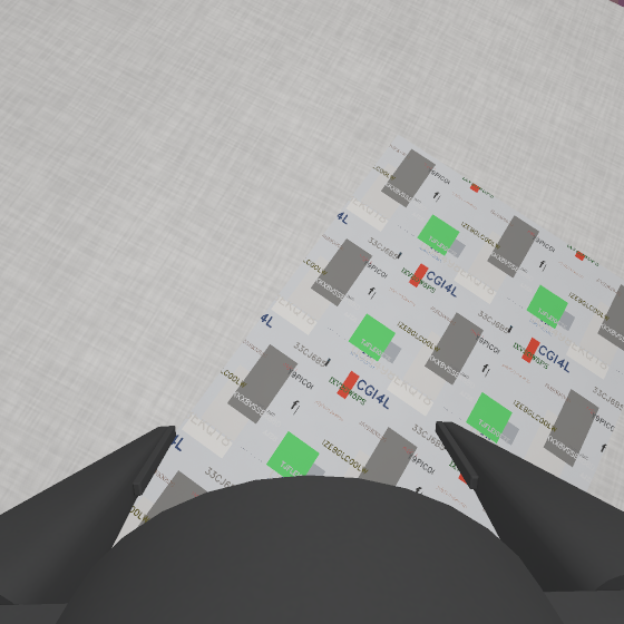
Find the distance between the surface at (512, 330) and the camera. Close to 243 mm.
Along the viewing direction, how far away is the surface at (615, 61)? Its depth is about 304 mm.
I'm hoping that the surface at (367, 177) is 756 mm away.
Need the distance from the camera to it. That's 259 mm.
